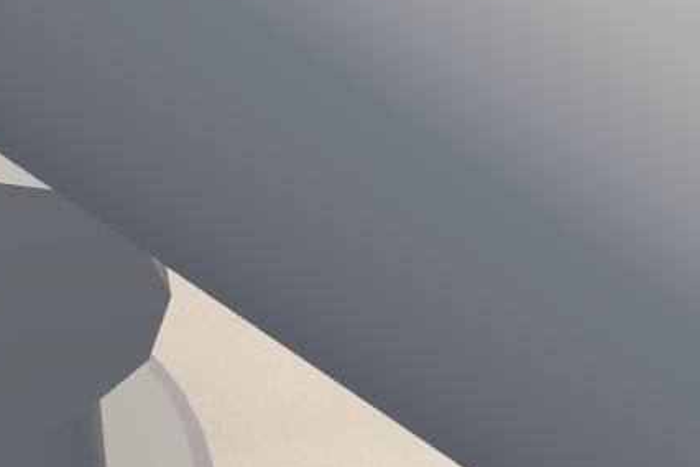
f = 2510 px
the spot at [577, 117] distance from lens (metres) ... 0.17
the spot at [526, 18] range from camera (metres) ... 0.17
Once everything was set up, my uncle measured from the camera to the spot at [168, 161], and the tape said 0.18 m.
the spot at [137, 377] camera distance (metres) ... 0.5
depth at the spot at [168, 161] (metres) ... 0.18
